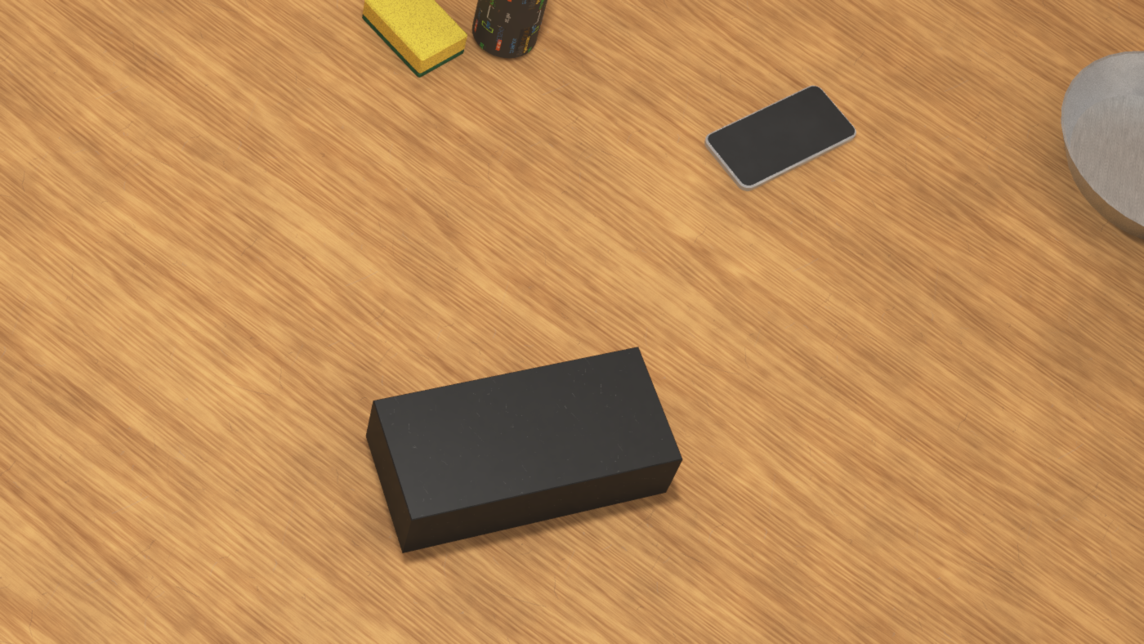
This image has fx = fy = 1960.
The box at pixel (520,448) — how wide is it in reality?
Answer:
My estimate is 0.4 ft.
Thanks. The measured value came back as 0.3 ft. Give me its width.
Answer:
That's given as 0.3 ft.
